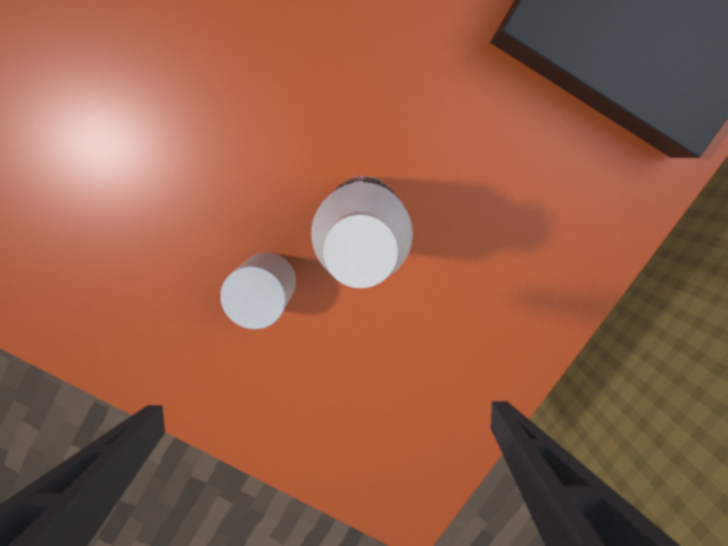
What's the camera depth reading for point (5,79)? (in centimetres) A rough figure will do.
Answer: approximately 31cm
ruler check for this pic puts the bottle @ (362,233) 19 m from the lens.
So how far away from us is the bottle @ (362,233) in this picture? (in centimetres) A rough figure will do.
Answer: It looks closer to 19cm, so I'd double-check that 19 m.
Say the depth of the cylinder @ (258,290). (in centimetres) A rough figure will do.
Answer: approximately 30cm
